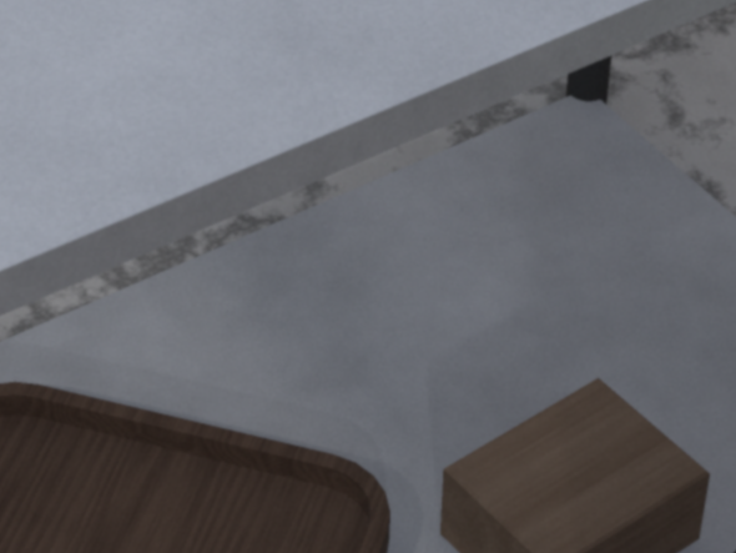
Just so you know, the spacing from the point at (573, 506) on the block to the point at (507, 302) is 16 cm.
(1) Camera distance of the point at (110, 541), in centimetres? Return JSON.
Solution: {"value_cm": 91.5}
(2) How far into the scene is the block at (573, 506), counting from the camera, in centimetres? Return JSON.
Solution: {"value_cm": 88.2}
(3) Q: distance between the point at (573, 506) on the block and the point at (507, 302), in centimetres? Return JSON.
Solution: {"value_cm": 16}
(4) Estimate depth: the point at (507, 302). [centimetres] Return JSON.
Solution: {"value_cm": 102.1}
